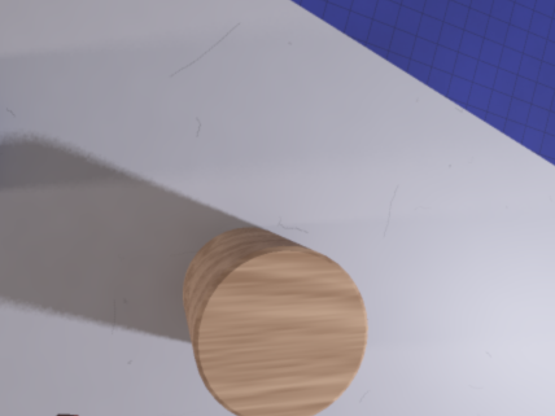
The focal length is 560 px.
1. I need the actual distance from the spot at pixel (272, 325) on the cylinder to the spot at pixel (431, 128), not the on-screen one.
14.5 cm
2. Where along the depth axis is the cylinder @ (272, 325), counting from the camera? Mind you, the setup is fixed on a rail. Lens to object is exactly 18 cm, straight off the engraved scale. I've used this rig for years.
18 cm
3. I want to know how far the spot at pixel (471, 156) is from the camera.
27.9 cm
